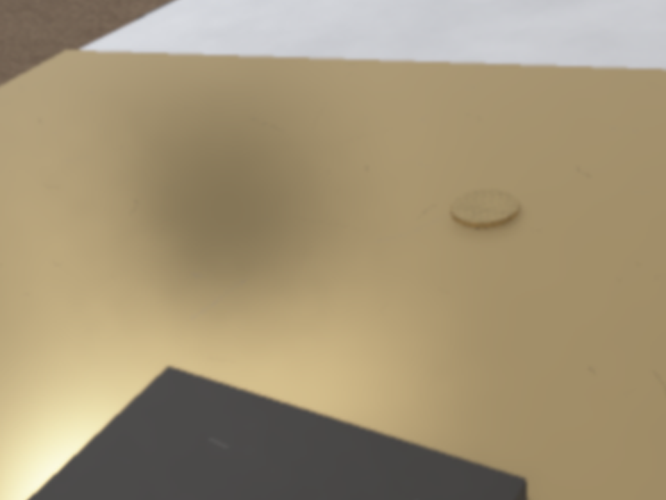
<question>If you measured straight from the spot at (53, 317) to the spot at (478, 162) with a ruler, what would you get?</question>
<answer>5.4 in</answer>
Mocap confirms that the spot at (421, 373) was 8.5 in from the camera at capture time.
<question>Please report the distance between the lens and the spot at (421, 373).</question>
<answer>8.5 in</answer>
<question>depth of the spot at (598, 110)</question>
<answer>12.5 in</answer>
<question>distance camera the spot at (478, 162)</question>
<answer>11.8 in</answer>
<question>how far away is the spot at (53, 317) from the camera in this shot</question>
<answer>10.1 in</answer>
